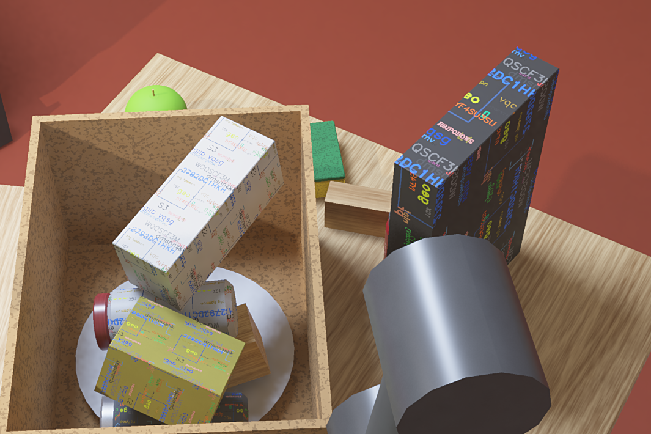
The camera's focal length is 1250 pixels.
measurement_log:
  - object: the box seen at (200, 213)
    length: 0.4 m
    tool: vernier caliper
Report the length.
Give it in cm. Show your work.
True size = 40.0 cm (from the question)
No estimate is needed, so the answer is 40.0 cm.
